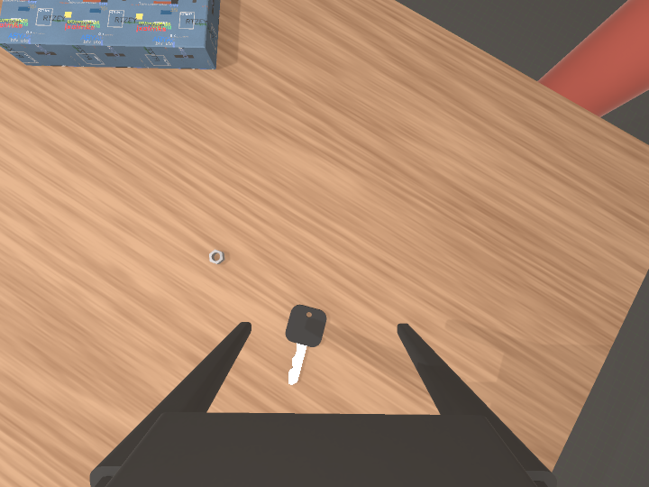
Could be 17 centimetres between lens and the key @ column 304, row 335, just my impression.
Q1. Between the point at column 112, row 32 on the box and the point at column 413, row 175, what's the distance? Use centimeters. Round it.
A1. ~25 centimetres.

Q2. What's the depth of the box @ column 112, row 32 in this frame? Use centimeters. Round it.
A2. ~20 centimetres.

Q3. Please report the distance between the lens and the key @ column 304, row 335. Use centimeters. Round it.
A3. ~20 centimetres.

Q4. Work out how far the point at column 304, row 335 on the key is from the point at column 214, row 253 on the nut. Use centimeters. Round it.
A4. ~9 centimetres.

